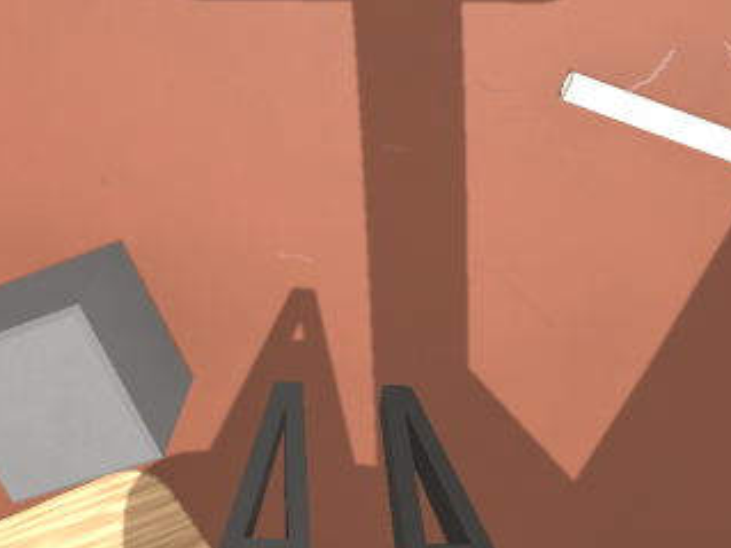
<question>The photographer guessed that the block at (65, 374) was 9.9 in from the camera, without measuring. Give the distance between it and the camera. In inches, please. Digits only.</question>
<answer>6.8</answer>
